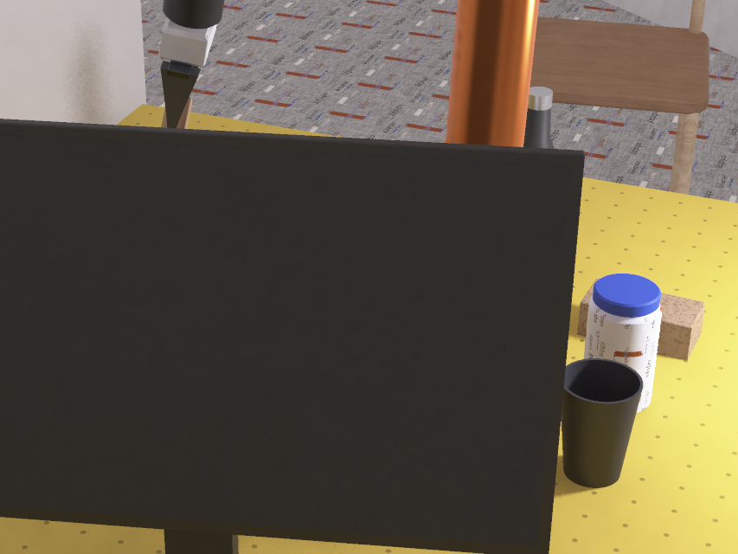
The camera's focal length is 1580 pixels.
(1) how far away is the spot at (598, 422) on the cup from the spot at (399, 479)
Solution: 341 mm
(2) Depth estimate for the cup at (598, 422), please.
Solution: 1485 mm
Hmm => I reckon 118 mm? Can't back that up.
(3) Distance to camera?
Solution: 1485 mm
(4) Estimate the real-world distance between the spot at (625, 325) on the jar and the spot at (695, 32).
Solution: 1984 mm
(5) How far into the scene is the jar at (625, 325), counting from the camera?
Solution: 1581 mm
